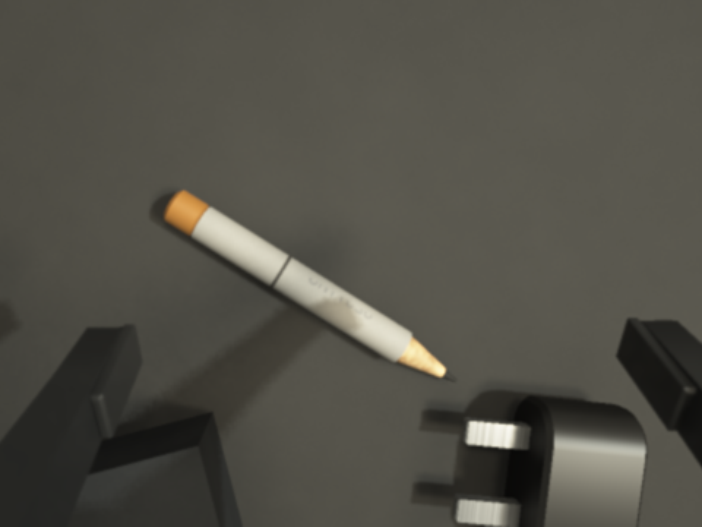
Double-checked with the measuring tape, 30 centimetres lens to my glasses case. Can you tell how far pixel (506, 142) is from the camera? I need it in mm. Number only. 177
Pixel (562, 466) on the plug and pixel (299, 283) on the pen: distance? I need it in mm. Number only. 84
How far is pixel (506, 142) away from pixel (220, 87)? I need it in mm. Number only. 86
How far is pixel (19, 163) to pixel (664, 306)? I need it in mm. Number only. 196
